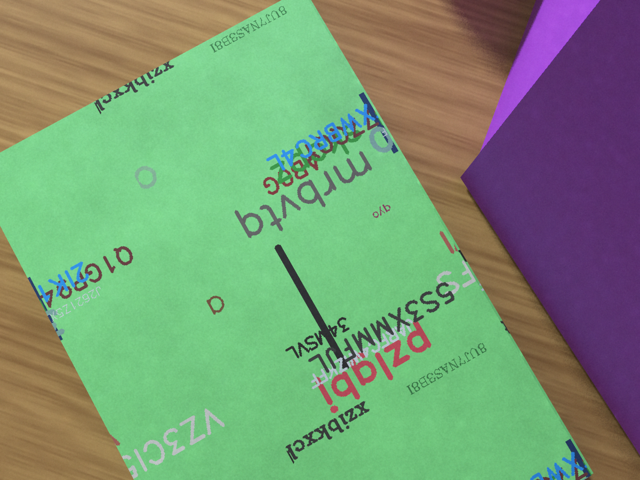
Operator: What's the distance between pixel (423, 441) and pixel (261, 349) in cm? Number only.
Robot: 6.3
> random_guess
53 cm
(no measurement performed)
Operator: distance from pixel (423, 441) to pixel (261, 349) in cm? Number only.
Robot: 6.3
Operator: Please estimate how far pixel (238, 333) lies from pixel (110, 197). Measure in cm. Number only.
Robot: 6.6
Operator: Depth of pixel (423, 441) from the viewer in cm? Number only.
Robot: 29
